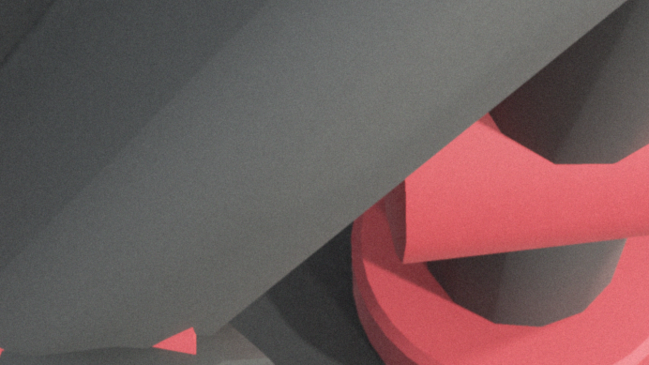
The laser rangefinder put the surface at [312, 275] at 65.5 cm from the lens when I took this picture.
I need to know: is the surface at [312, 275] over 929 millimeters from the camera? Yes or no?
no
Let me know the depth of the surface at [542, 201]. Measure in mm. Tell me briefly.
The depth is 454 millimeters.
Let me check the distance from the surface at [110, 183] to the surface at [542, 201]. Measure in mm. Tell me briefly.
Straight line: 209 millimeters.
